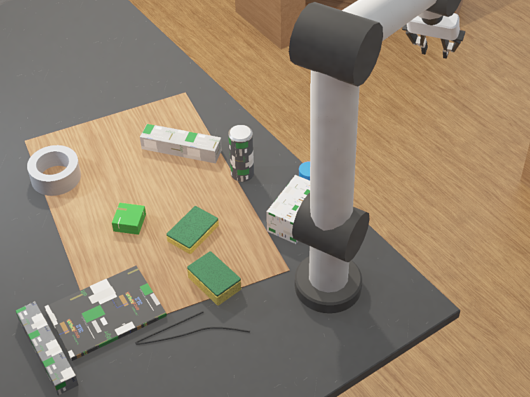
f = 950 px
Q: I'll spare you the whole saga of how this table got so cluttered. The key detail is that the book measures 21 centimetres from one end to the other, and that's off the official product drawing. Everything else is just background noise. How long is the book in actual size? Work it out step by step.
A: Actual size ≈ 21.0 cm (as stated)
No estimate is needed, so the answer is 21.0 cm.
